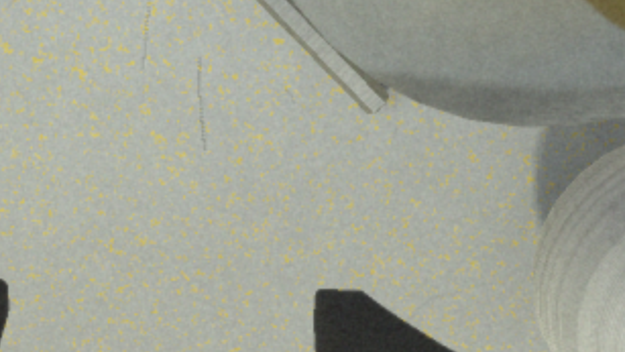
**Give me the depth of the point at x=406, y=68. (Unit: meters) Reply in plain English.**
Estimated at 0.08 m.

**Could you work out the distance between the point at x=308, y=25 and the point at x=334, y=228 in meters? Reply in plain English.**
About 0.053 m, straight-line.

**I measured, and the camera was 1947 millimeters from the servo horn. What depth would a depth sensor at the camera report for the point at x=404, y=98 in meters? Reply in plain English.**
0.21 m or so.

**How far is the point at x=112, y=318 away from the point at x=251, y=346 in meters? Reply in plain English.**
roughly 0.037 m

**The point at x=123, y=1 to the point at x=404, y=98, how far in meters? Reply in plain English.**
About 0.069 m apart.

